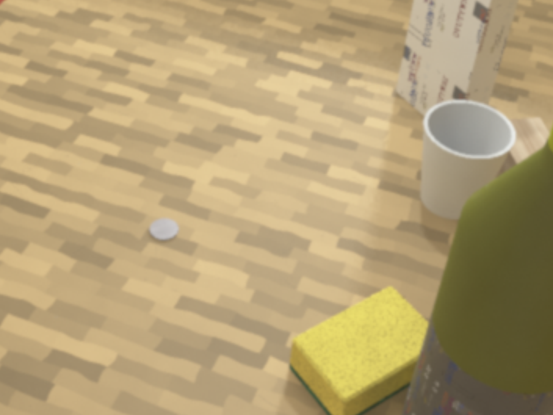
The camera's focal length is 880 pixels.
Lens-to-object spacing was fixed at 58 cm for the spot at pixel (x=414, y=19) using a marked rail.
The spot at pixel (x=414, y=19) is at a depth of 58 cm.
